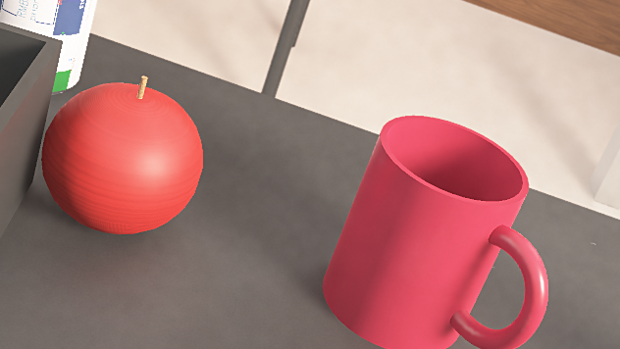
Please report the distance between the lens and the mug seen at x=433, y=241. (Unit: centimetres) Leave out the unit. 44.2
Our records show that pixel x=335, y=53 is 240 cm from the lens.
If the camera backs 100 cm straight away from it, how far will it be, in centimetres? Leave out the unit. 340
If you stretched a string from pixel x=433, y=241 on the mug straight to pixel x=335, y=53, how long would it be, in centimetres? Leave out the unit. 197.4
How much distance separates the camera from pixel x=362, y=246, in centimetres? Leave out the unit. 47.1
